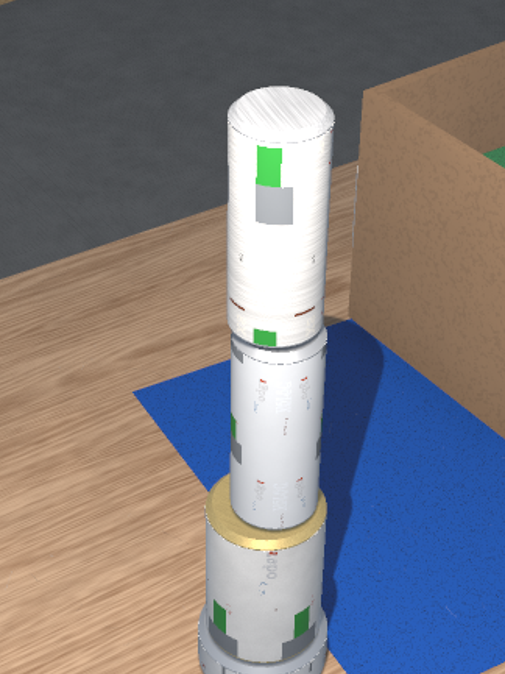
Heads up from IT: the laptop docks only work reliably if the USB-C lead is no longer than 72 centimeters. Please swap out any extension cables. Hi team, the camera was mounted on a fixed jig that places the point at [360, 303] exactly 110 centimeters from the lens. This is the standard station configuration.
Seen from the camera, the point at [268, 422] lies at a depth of 71.3 centimeters.
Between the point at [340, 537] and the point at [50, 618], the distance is 18.9 centimeters.
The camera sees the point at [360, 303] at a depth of 110 centimeters.
